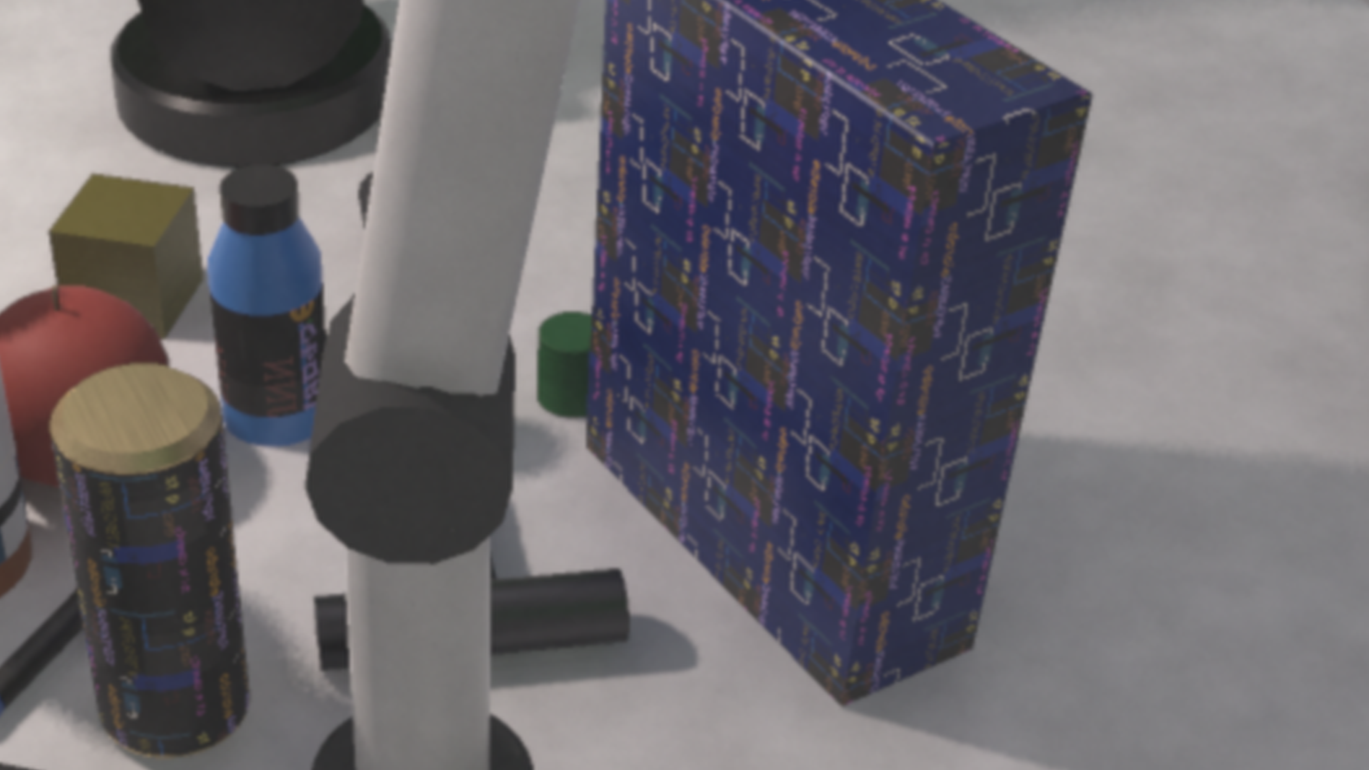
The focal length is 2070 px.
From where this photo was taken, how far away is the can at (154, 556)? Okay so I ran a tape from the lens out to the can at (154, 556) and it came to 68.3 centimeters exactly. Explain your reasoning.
Distance ≈ 68.3 cm (from the question)
So the depth is 68.3 cm.
